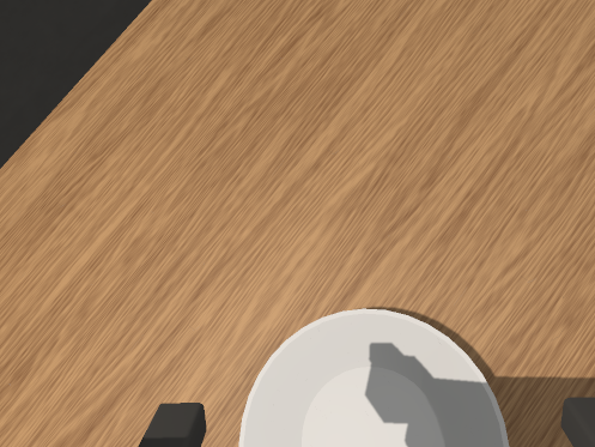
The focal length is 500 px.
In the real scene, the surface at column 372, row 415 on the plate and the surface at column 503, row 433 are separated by 78 mm, point to point.
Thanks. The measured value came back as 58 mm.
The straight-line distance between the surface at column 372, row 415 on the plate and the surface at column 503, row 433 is 58 mm.
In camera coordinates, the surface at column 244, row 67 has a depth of 313 mm.
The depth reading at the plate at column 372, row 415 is 232 mm.
